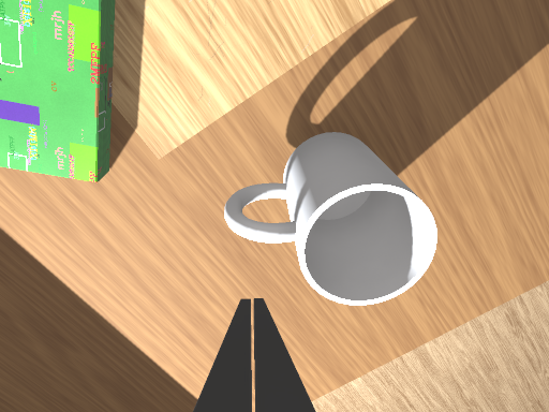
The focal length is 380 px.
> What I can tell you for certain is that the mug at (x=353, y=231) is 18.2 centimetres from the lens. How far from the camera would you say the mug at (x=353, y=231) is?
18.2 centimetres
